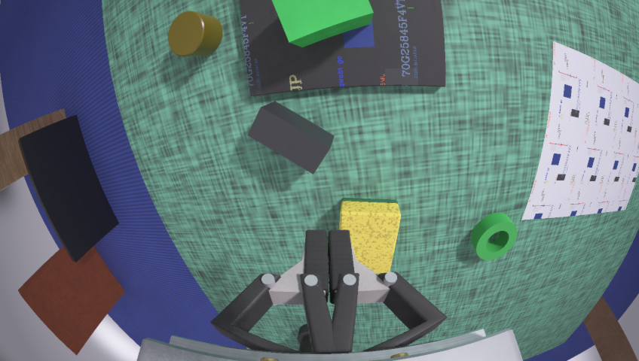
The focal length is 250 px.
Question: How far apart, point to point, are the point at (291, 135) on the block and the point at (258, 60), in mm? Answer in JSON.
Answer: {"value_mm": 75}

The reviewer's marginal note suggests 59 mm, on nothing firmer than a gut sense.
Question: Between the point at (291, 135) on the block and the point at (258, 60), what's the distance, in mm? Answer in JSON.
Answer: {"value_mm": 75}

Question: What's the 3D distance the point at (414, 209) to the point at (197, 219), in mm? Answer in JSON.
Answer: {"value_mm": 265}

